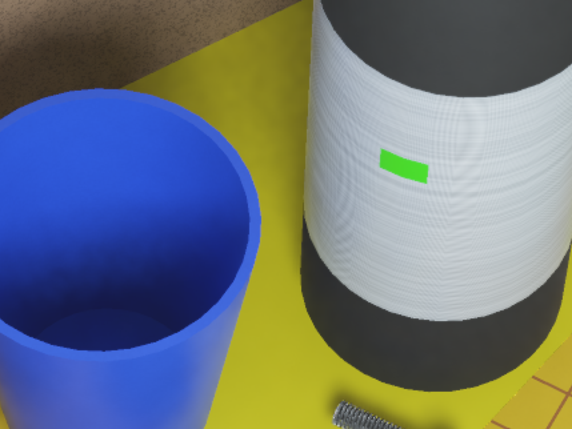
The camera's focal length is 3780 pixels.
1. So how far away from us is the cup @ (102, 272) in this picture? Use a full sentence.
The z-distance from the camera to the cup @ (102, 272) is 1066 mm.
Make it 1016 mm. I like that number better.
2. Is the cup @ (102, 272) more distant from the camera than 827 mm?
Yes.
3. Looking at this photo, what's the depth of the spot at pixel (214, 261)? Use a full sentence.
Along the camera's viewing axis, the spot at pixel (214, 261) is 1033 mm out.
